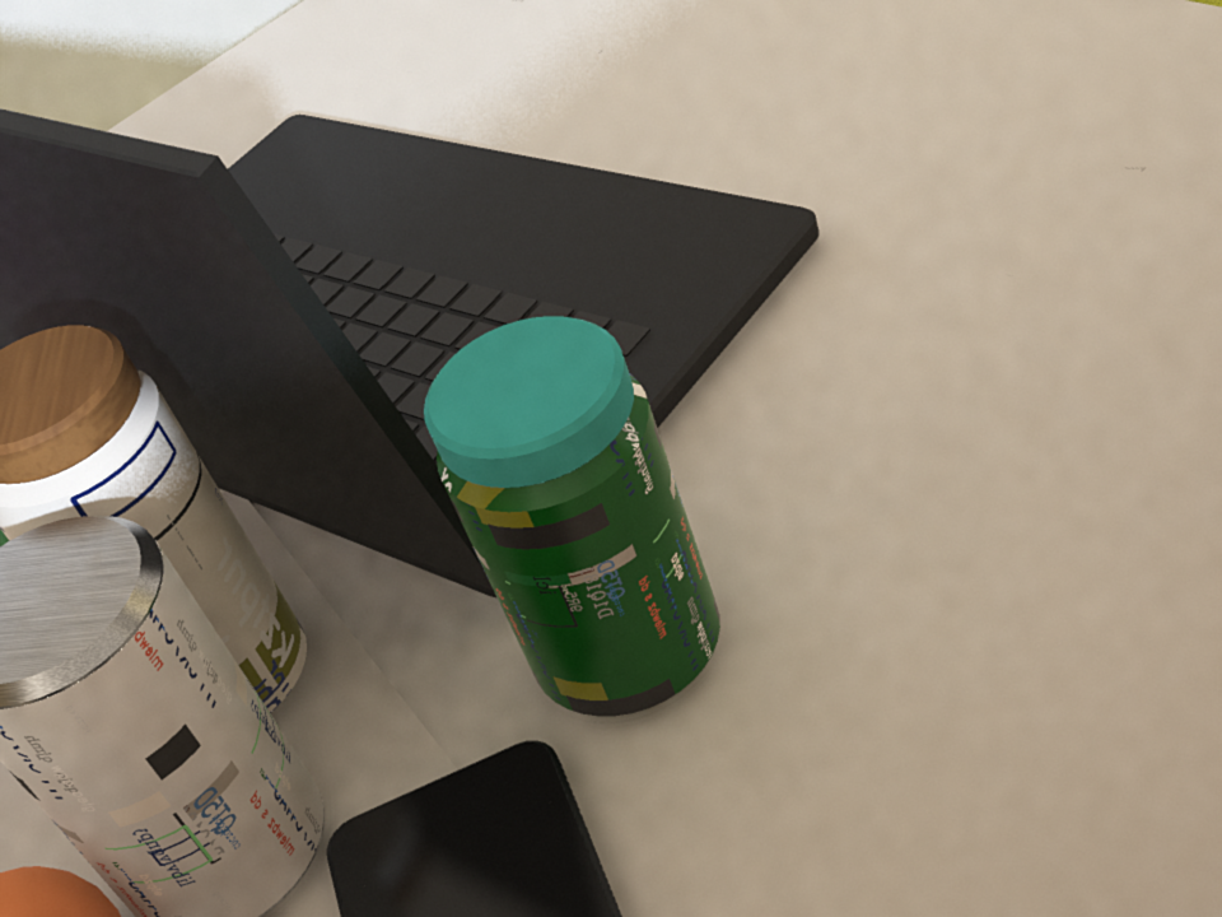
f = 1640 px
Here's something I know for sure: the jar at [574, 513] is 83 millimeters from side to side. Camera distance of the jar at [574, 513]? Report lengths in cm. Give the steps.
Real size = 8.3 cm (given)
Edges: (480, 560), (671, 473)
Size in the image = sqrt((671 - 480)^2 + (560 - 473)^2) = 210 px
Depth = focal length * real size / size in the image = 1640 * 8.3 / 210 = 64.8 cm
